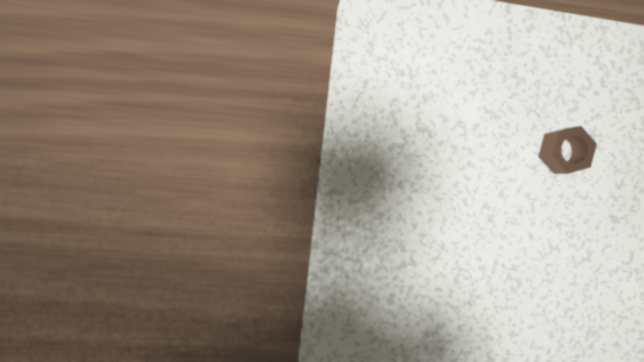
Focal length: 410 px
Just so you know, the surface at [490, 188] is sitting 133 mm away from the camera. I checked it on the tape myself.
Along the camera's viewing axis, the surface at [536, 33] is 134 mm out.
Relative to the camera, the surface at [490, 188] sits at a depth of 133 mm.
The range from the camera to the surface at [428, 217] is 131 mm.
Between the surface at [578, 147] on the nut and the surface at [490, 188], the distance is 31 mm.
